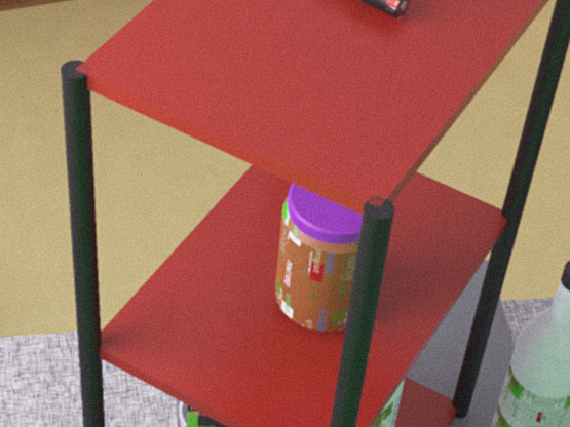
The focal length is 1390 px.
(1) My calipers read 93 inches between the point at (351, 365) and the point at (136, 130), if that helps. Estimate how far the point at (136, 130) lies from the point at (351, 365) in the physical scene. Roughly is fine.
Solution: 93 inches.
